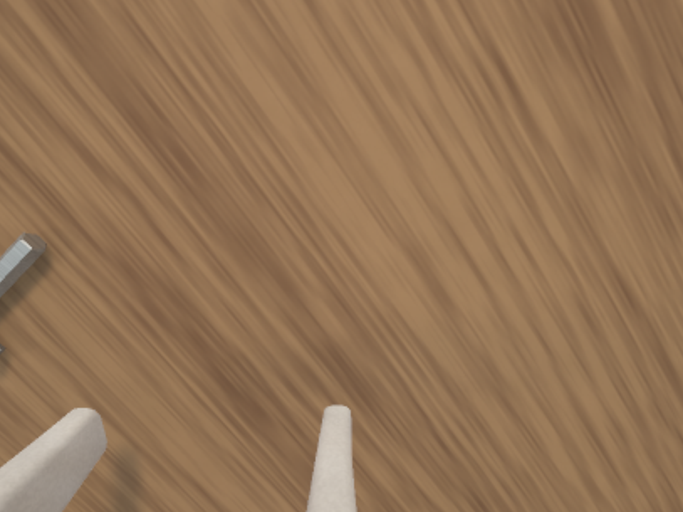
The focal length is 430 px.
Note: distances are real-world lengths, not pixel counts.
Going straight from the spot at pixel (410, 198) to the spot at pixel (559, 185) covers 3.8 centimeters.
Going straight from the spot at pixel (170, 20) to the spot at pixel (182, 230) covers 4.9 centimeters.
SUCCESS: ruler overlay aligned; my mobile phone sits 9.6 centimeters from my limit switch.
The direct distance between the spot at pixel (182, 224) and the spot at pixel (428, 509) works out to 11.7 centimeters.
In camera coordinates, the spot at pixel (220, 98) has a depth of 10.6 centimeters.
